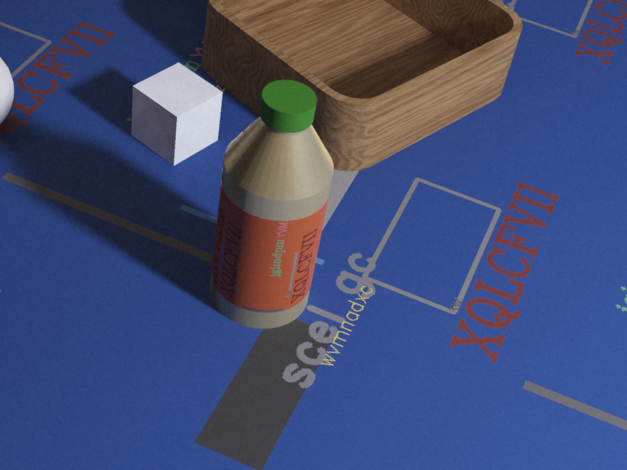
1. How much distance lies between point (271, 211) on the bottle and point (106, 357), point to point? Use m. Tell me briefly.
Straight line: 0.136 m.
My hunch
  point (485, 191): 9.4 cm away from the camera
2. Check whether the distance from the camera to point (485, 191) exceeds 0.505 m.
yes
